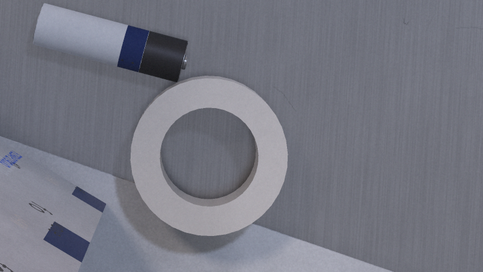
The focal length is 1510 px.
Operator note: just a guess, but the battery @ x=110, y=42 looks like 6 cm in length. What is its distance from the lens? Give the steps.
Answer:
Physical size ≈ 5.1 cm
Edges: (36, 23), (186, 62)
Size in the image = √((186 − 36)² + (62 − 23)²) = 155 px
Depth = focal length × physical size / size in the image = 1510 × 5.1 / 155 = 49.7 cm
